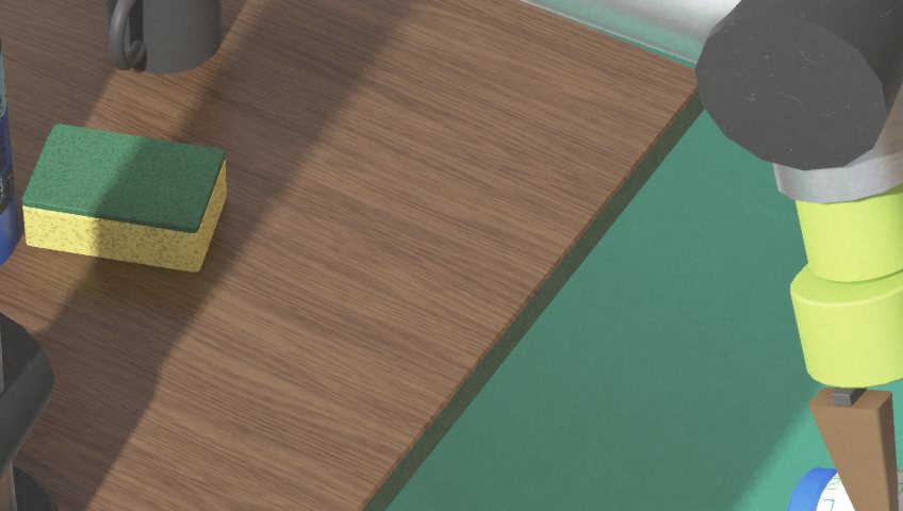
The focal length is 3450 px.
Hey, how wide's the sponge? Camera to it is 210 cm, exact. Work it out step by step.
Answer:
Distance = 210.0 cm (from the question)
Edge pixels: (114, 259), (134, 135)
Size in the image = √((134 − 114)² + (259 − 135)²) = 126 px
Real size = distance × size in the image / focal length = 210.0 × 126 / 3450 = 7.7 cm
